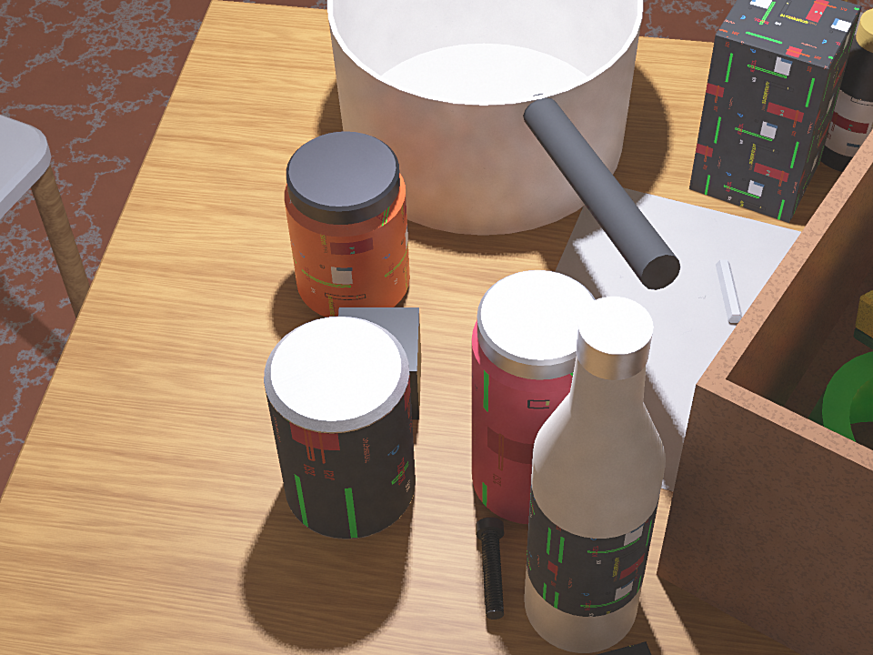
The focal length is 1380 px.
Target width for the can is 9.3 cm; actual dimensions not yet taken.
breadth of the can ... 7.2 cm
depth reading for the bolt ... 73.3 cm
